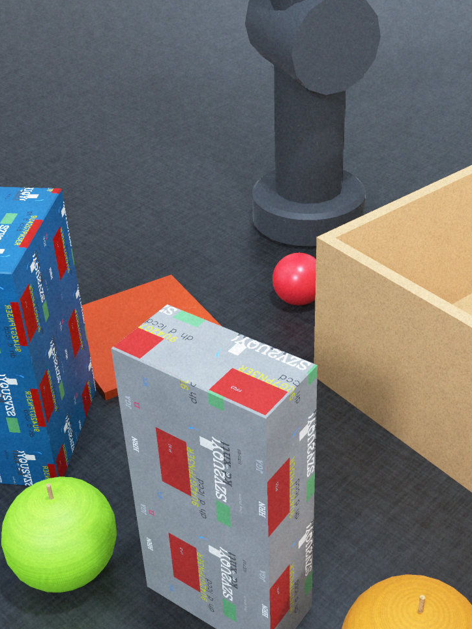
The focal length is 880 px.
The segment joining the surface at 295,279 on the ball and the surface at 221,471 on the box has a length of 12 inches.
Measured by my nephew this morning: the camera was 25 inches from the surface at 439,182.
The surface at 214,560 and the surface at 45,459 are 6 inches apart.
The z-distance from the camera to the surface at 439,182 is 25 inches.
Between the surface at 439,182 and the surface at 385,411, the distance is 7 inches.
